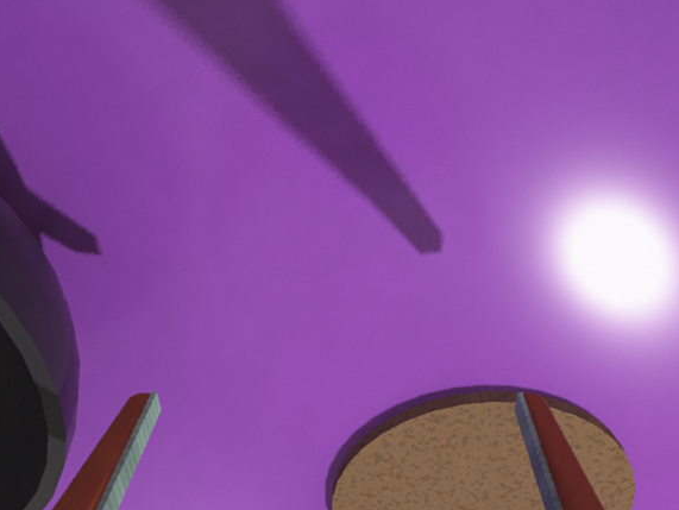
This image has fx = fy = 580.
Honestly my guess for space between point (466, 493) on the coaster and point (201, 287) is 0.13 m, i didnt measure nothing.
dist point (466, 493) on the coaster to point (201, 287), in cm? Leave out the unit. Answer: 9.8
